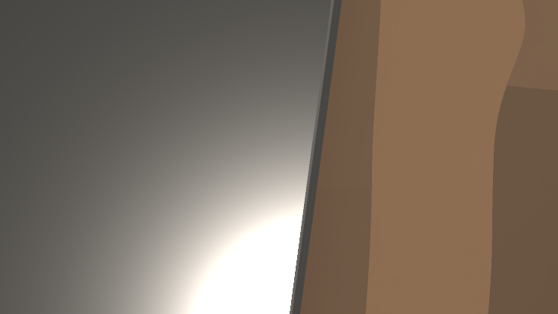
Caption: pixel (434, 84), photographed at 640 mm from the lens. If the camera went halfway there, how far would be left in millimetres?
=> Going by the figure you gave, it's 320 mm.
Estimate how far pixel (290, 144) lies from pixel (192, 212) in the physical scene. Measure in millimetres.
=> It comes to 24 mm.
